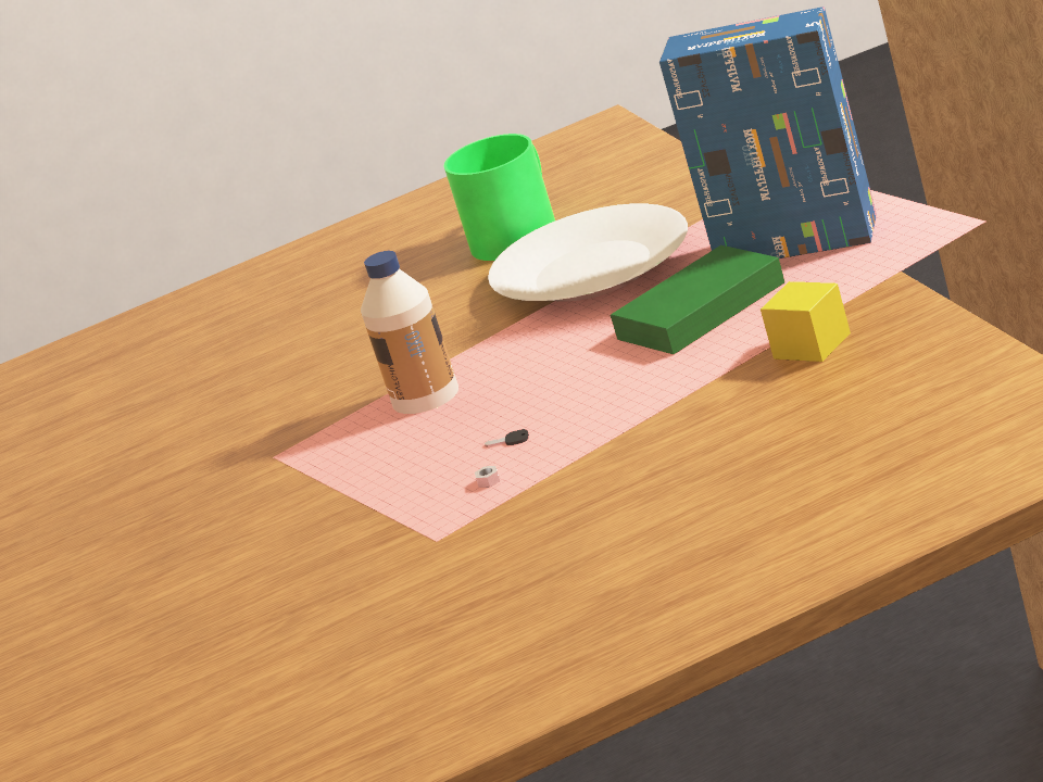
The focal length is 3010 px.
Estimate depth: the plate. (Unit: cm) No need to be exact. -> 296 centimetres
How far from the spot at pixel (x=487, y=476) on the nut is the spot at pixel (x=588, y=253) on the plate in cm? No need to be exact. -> 44 centimetres
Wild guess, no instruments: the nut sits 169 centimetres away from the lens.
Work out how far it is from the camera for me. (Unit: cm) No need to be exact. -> 258 centimetres
